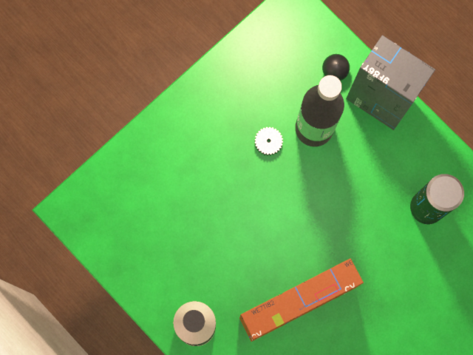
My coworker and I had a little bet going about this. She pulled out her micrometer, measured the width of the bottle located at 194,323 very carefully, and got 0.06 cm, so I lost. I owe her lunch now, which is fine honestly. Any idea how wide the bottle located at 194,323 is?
0.06 cm can't be right. It looks like about 0.06 metres.
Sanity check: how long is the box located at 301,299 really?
0.18 metres.
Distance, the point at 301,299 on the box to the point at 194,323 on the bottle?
0.16 metres.
